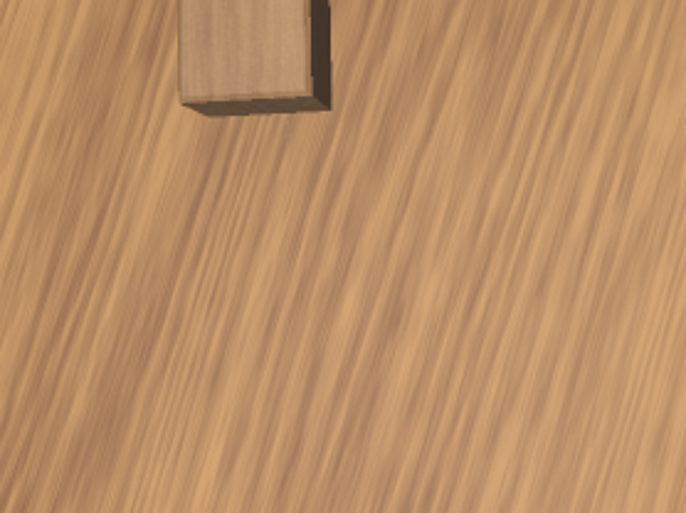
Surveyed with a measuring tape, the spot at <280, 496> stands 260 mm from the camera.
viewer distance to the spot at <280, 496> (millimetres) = 260
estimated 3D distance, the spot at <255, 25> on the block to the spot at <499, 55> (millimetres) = 54
